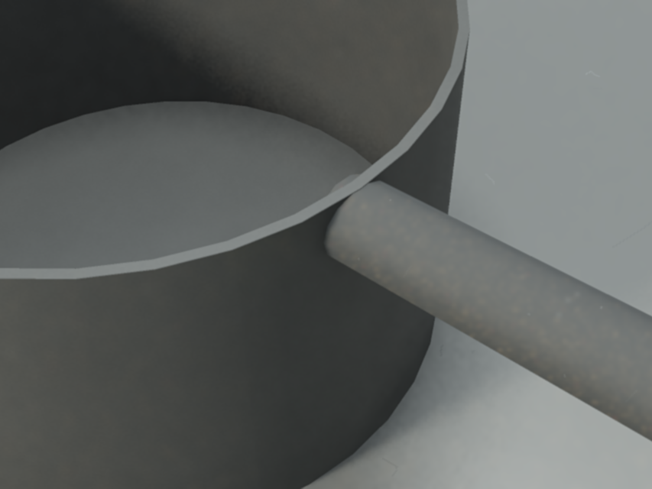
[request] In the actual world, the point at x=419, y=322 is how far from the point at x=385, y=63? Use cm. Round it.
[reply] approximately 10 cm
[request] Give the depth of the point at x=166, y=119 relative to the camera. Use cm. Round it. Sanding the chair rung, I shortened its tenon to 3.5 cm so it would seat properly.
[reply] approximately 46 cm
